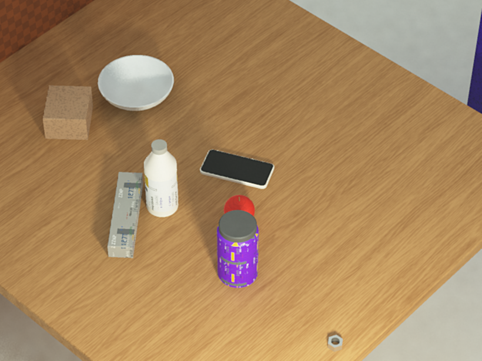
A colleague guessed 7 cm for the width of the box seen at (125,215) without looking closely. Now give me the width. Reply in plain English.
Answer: The width of the box seen at (125,215) is 5 cm.
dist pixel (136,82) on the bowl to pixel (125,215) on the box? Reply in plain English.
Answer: Going straight from pixel (136,82) on the bowl to pixel (125,215) on the box covers 41 cm.
